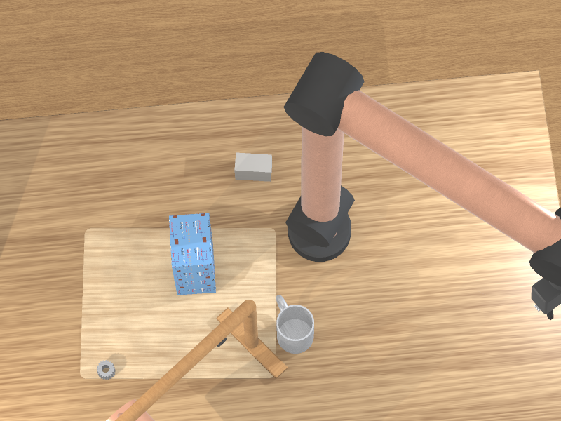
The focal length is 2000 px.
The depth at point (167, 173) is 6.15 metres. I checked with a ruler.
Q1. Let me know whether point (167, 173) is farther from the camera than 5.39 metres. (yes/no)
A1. Yes.

